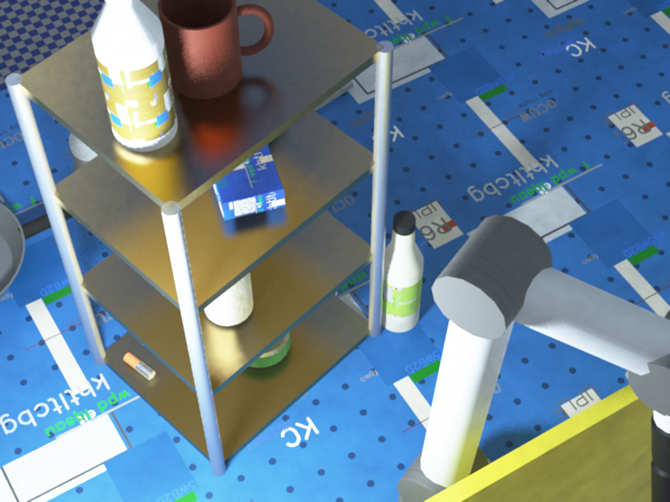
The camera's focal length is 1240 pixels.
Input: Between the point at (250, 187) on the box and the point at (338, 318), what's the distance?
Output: about 0.43 meters
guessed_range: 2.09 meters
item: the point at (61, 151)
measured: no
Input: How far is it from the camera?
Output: about 2.02 meters
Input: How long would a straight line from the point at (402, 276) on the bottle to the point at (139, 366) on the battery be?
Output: about 0.39 meters
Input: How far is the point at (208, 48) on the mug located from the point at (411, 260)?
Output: about 0.54 meters
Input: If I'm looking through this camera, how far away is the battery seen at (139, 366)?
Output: about 1.75 meters
